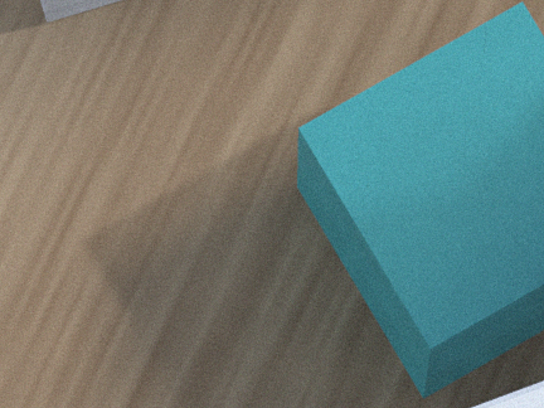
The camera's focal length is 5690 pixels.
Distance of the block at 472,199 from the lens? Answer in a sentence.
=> The block at 472,199 is at a depth of 0.93 metres.
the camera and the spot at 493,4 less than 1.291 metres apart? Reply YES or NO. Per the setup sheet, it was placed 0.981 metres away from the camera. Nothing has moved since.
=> YES
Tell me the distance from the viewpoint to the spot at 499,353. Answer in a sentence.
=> The spot at 499,353 is at a depth of 0.965 metres.
